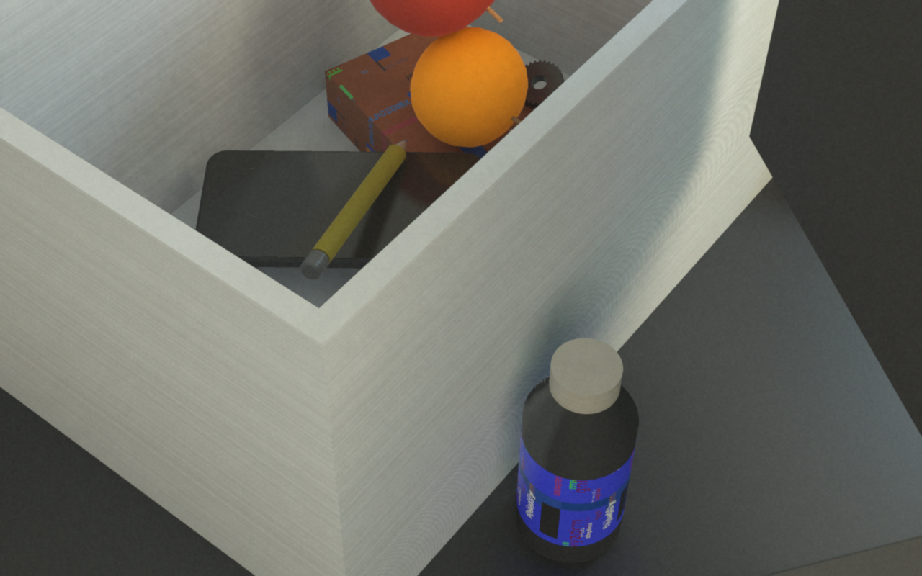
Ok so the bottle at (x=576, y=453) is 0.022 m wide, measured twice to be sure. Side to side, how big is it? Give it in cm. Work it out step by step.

Actual size ≈ 2.2 cm, as given
Answer: 2.2 cm
